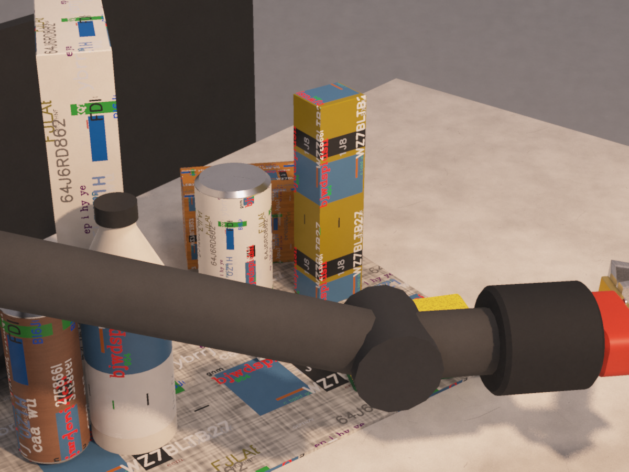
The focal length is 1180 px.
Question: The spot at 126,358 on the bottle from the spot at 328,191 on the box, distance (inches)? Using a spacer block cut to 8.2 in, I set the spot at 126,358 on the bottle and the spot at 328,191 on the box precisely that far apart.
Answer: That's given as 8.2 in.

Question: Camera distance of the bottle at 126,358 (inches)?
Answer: 26.9 in.

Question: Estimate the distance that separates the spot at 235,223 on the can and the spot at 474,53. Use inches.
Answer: It comes to 82.6 in.

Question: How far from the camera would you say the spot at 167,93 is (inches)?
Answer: Depth: 52.4 in.

